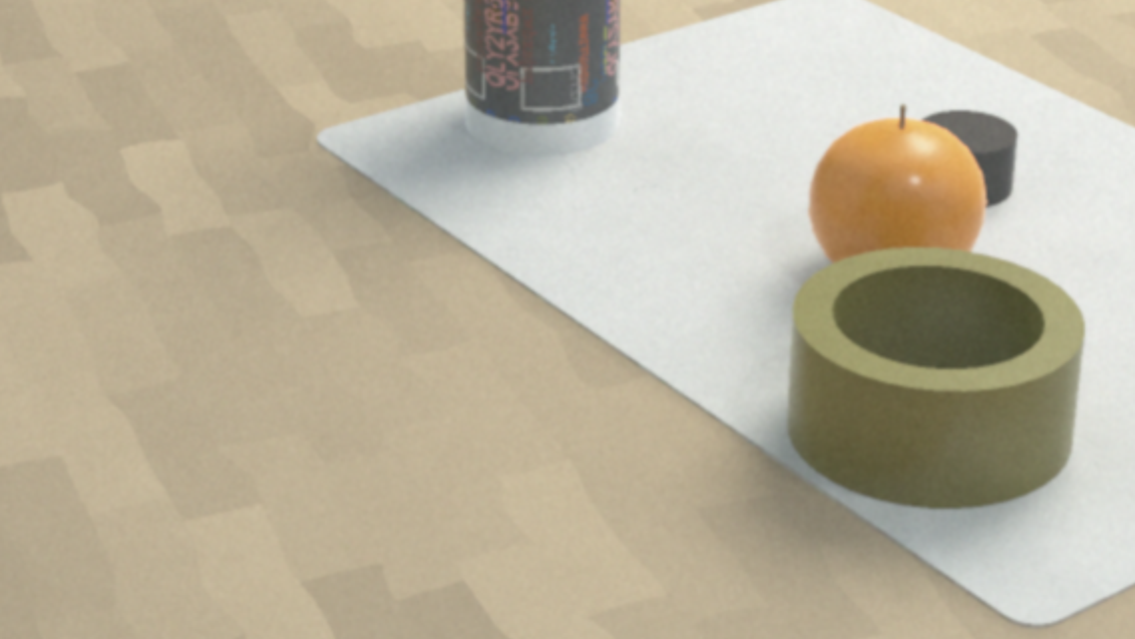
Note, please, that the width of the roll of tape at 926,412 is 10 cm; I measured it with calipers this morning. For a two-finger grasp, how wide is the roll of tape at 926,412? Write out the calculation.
Real size ≈ 10.0 cm (from the question)
So the width is 10.0 cm.
